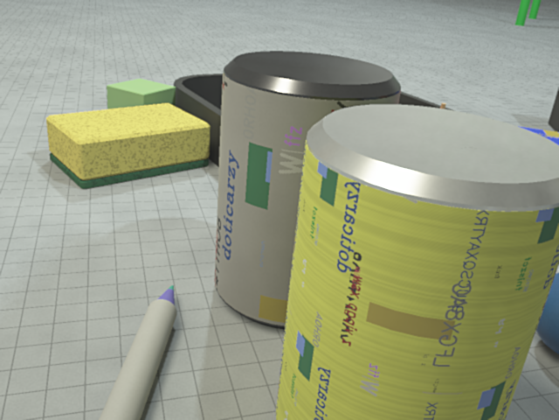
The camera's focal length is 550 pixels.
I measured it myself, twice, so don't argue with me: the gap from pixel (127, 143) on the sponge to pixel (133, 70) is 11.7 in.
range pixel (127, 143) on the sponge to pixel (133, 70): 11.7 in
